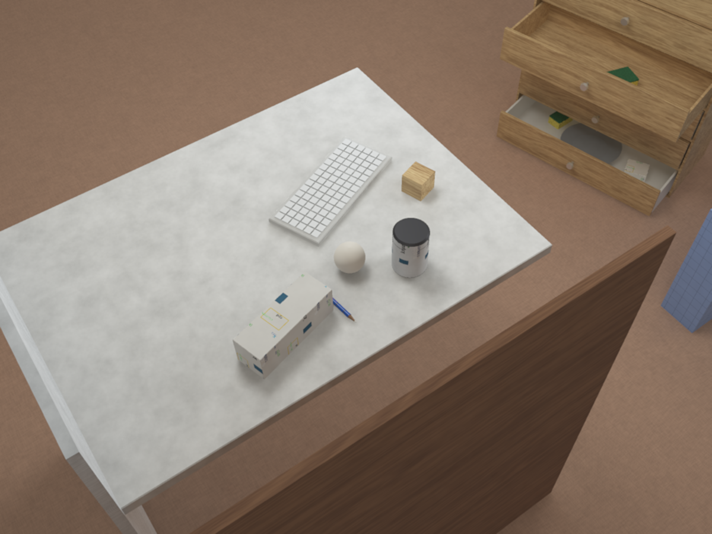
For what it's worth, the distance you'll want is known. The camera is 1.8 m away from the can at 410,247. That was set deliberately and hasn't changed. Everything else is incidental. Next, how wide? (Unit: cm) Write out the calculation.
Distance ~ 180.0 cm (your figure)
Edge pixels: (392, 247), (428, 248)
Size in pixels = sqrt((428 - 392)**2 + (248 - 247)**2) = 36 px
Focal length ~ 780 px
Physical size = distance * size in pixels / focal length = 180.0 * 36 / 780 = 8.3 cm
